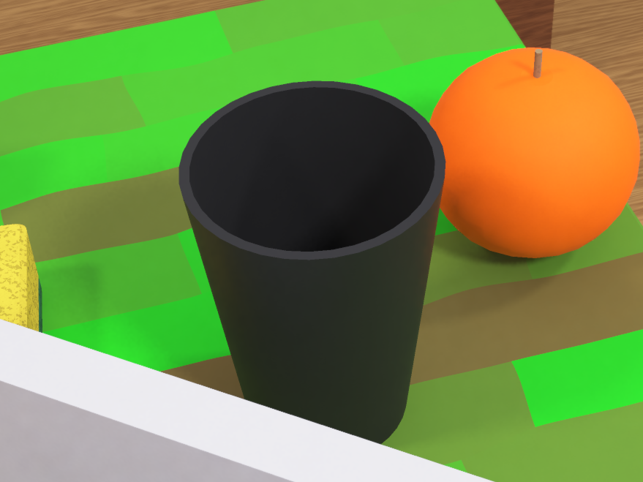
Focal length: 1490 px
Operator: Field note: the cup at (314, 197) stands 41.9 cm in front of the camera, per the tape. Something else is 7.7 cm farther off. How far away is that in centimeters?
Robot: 49.6
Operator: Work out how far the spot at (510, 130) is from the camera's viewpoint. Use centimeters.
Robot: 43.6
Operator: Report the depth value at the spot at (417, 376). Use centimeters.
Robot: 44.4
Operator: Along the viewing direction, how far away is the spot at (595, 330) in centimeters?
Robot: 45.3
